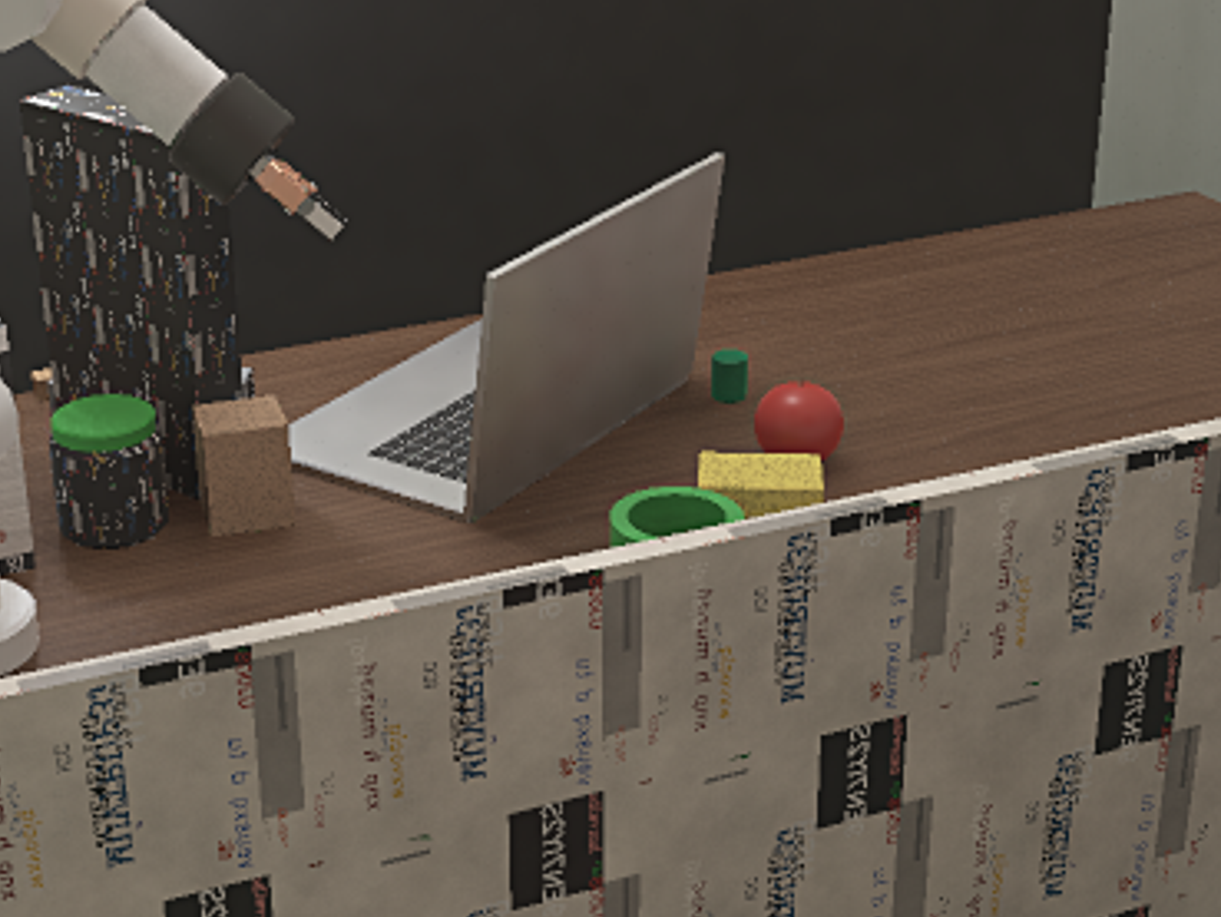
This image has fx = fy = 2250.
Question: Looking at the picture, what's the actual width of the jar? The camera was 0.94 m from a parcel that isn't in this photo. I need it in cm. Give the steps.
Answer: Depth ≈ 177.3 cm
Endpoints: (55, 477), (164, 466)
Size in pixels = √((164 - 55)² + (477 - 466)²) = 110 px
True size = depth × size in pixels / focal length = 177.3 × 110 / 2250 = 8.7 cm
